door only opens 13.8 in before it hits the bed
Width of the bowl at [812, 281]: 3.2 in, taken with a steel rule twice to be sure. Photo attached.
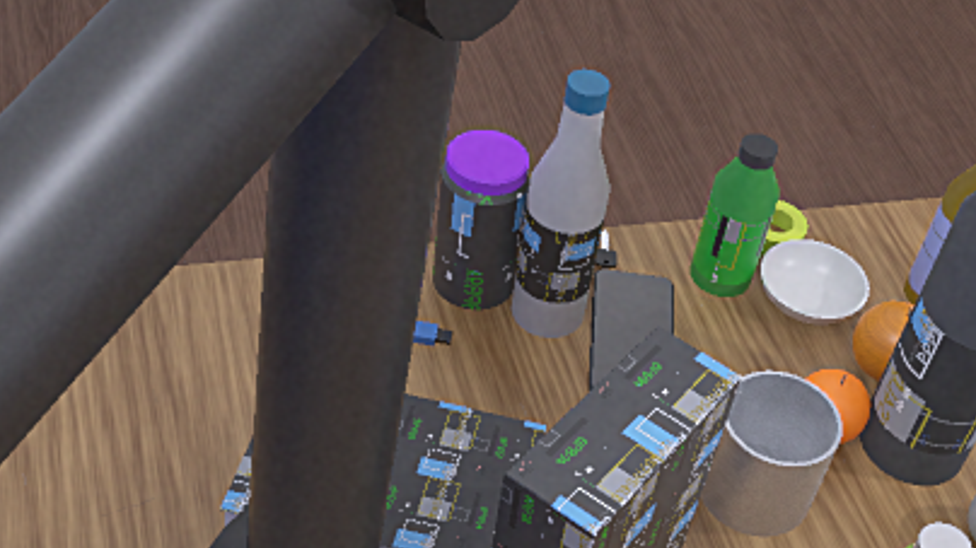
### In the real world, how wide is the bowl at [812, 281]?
3.2 in

